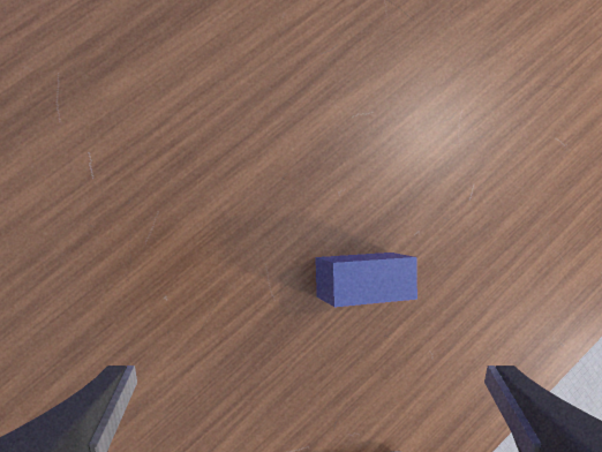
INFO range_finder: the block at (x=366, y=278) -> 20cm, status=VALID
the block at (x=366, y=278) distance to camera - 20cm
